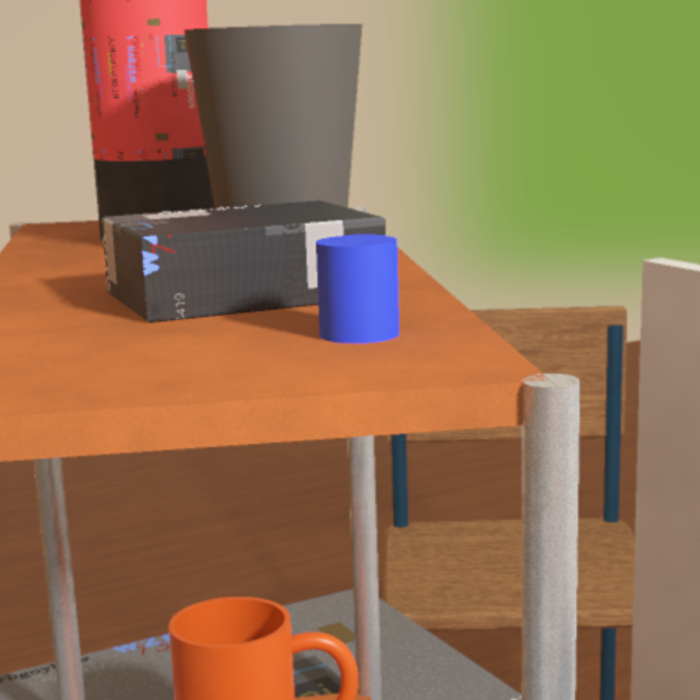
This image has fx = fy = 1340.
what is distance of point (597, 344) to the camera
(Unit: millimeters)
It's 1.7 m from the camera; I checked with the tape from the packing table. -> 1700 mm.
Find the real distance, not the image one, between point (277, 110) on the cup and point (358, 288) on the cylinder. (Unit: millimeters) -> Approximately 111 mm.
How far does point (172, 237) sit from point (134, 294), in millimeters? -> Approximately 21 mm.
